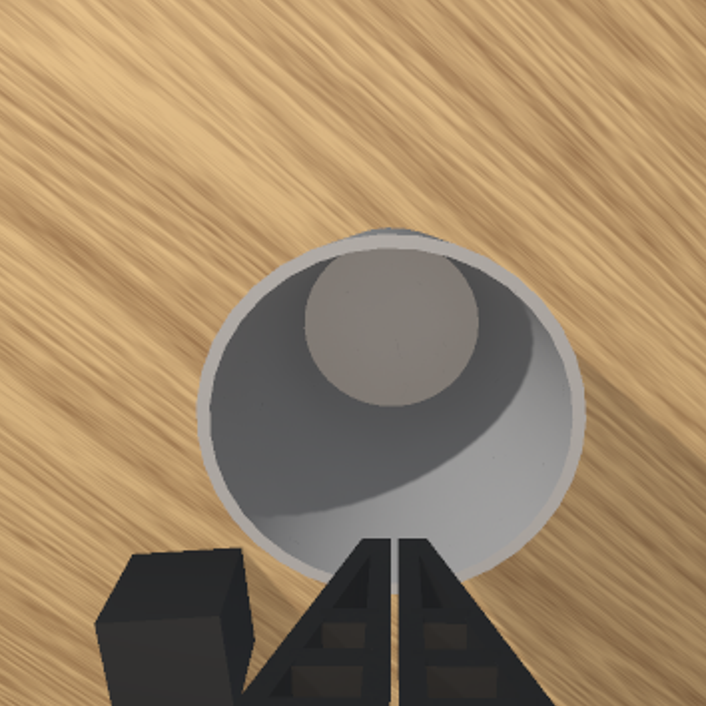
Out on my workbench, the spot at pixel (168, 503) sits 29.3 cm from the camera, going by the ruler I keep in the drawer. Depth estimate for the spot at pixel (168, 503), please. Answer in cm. 29.3 centimetres
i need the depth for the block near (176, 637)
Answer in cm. Approx. 26.3 centimetres
